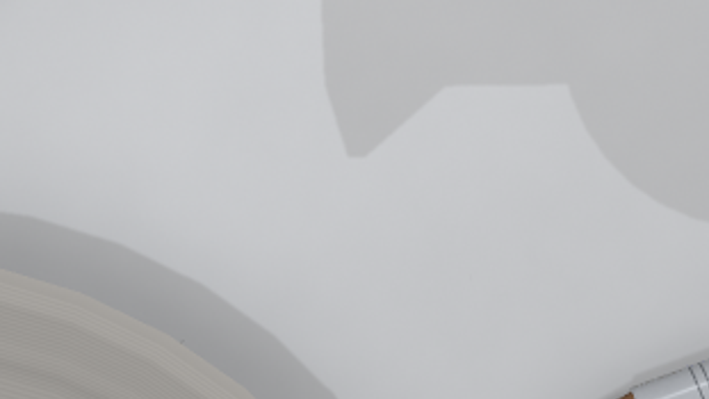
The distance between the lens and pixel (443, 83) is 0.257 meters.
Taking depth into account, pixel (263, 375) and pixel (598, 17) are 0.121 meters apart.
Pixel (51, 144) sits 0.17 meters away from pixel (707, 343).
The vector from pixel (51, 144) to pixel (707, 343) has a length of 0.17 meters.
